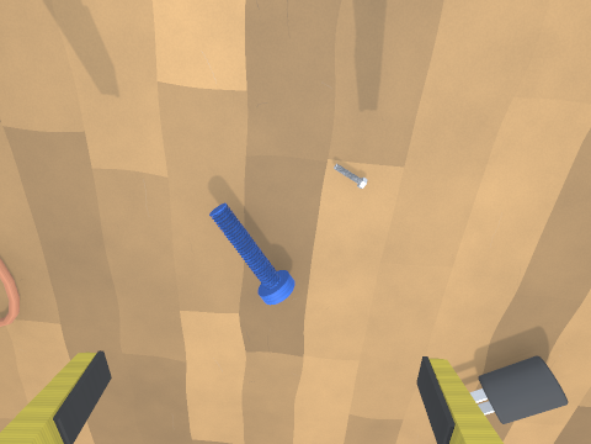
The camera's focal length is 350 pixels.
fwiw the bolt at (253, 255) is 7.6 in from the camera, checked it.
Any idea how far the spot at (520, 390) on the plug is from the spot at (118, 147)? 10.8 in.
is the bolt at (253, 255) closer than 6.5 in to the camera No.
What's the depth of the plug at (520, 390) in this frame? 8.6 in.
